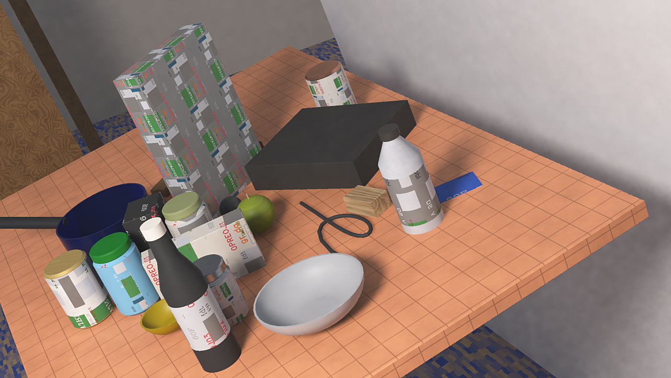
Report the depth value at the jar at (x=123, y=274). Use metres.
1.6 metres

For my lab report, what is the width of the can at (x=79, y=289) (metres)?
0.07 metres

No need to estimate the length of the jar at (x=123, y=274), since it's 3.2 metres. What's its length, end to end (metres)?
3.2 metres can't be right. It looks like about 0.13 metres.

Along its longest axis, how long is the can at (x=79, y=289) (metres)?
0.13 metres

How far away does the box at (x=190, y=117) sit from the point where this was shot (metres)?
1.79 metres

